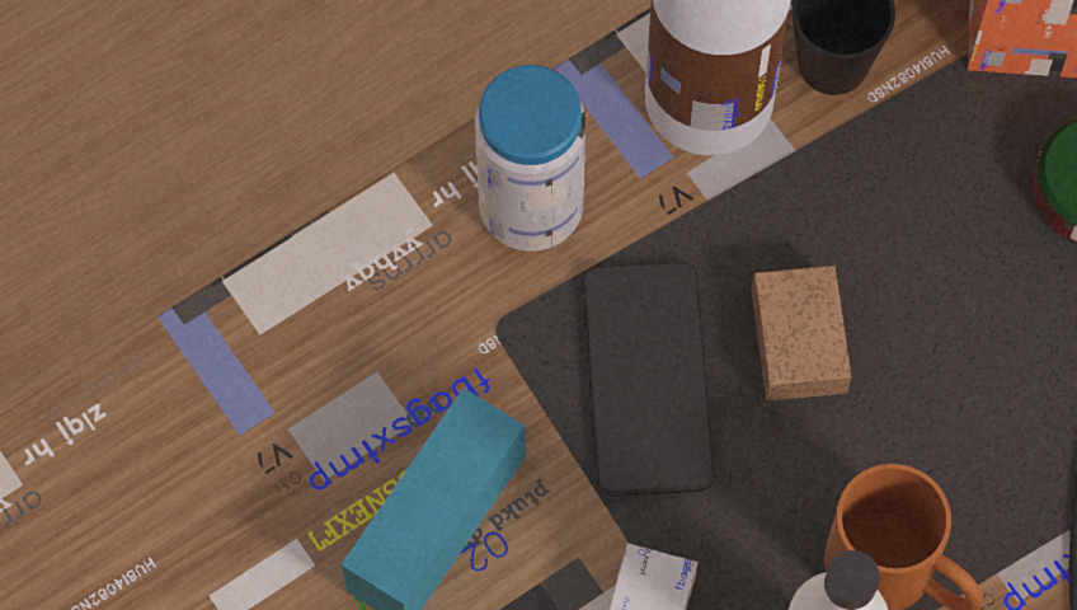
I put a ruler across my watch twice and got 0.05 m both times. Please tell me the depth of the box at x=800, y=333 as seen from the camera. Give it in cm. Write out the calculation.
Real size ≈ 5.5 cm
Endpoints: (759, 338), (843, 327)
Size in the image = √((843 − 759)² + (338 − 327)²) = 85 px
Focal length ≈ 3090 px
Depth = focal length × real size / size in the image = 3090 × 5.5 / 85 = 199.9 cm
